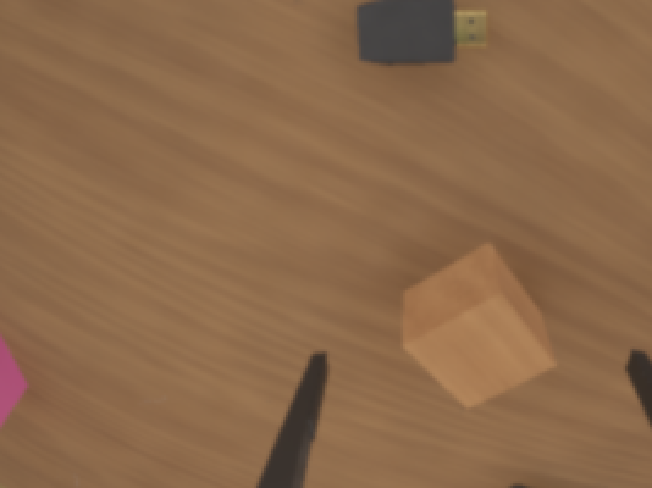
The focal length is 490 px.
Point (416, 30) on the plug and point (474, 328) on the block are 69 mm apart.
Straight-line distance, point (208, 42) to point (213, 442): 157 mm.
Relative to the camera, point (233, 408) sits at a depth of 177 mm.
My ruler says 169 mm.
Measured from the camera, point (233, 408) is 169 mm away.
